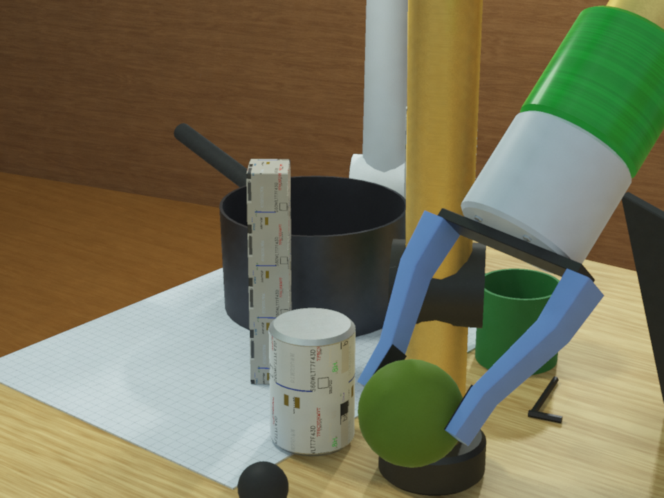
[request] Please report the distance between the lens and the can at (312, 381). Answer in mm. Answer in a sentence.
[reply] In camera coordinates, the can at (312, 381) has a depth of 1127 mm.
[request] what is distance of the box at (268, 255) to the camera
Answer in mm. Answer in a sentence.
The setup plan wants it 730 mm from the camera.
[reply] Measured from the camera, the box at (268, 255) is 1238 mm away.
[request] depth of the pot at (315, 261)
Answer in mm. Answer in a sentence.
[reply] Seen from the camera, the pot at (315, 261) lies at a depth of 1345 mm.
